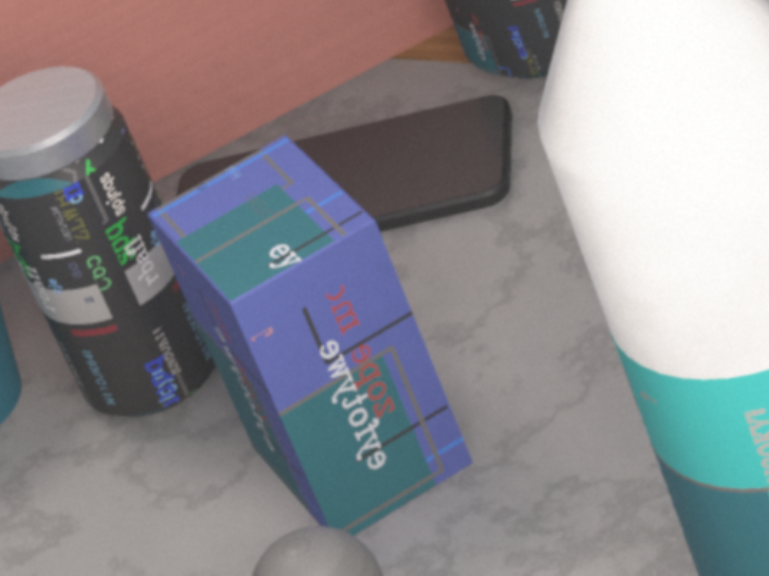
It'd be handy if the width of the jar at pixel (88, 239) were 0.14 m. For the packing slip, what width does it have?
0.05 m
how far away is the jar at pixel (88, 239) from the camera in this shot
1.26 m
